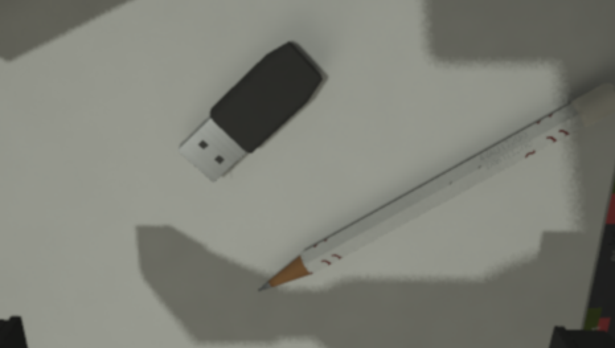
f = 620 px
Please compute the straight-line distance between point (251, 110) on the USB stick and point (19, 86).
~5.5 cm.

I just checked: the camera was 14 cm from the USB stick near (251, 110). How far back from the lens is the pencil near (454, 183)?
~15 cm.

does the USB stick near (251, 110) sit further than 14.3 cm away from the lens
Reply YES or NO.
NO.

